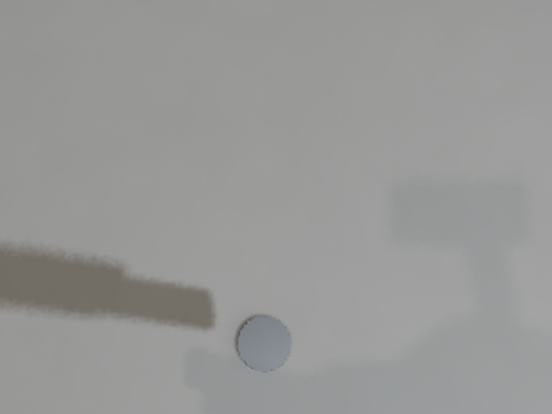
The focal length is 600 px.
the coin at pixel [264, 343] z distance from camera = 23.3 centimeters
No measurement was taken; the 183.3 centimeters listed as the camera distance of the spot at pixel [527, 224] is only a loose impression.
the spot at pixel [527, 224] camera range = 27.2 centimeters
